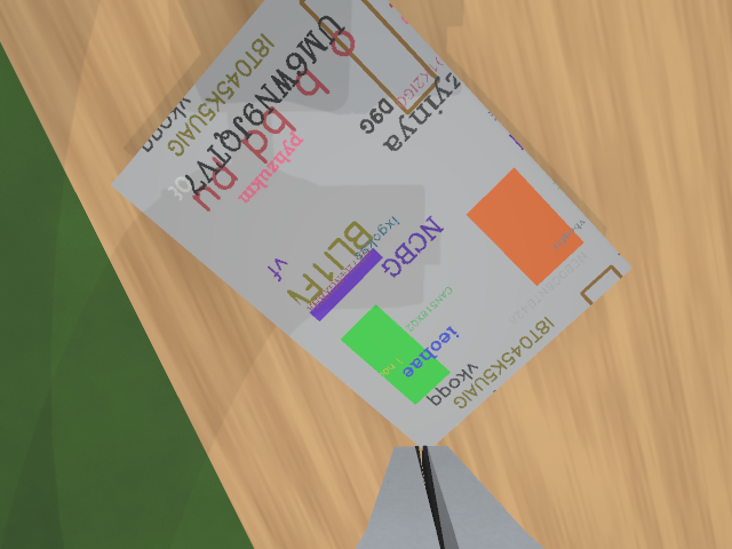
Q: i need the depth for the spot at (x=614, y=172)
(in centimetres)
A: approx. 22.7cm
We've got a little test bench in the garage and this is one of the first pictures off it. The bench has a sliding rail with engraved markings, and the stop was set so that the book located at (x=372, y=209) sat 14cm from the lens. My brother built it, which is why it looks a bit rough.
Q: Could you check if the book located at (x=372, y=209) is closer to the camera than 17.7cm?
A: yes
